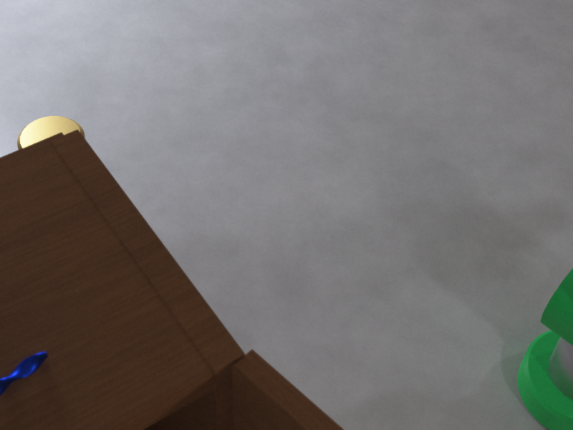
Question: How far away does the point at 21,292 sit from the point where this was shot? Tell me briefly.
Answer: Roughly 476 millimetres from the viewpoint.

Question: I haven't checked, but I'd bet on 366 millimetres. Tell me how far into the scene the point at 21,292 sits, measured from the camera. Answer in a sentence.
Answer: It's roughly 476 millimetres from the lens.

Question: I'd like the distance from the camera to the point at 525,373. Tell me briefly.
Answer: Estimated at 936 millimetres.

